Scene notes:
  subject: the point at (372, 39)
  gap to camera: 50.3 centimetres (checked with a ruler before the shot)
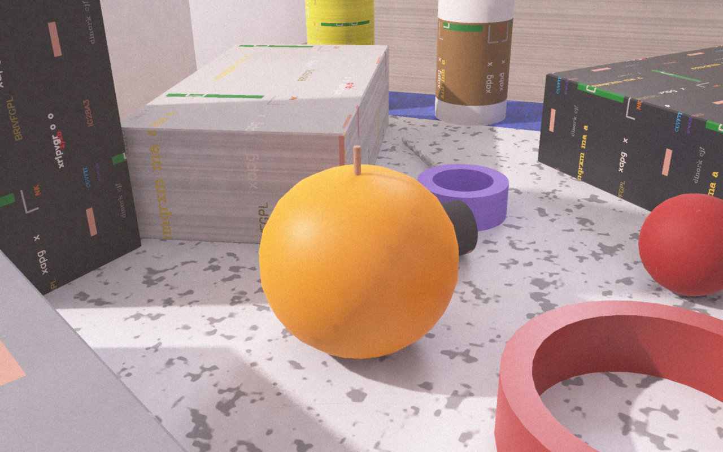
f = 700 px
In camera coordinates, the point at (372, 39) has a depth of 50.3 centimetres.
